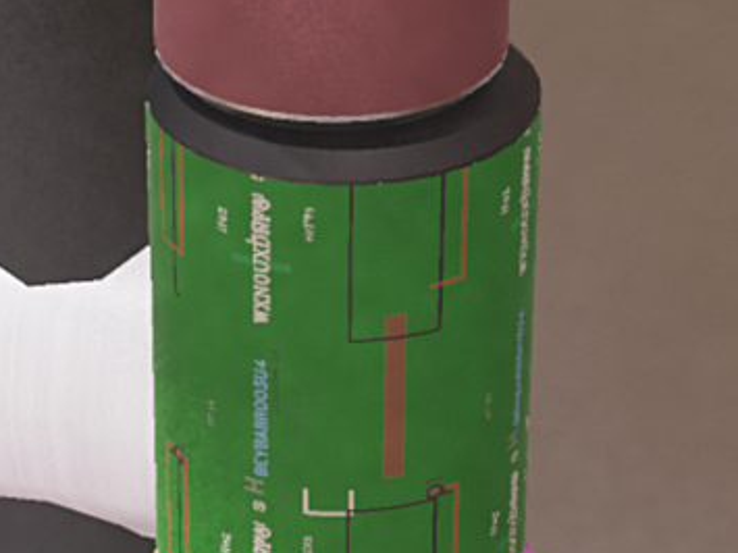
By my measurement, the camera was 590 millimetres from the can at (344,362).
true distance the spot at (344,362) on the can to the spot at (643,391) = 1525 millimetres
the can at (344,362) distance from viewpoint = 590 millimetres
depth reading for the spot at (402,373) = 593 millimetres
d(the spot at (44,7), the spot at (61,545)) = 136 millimetres
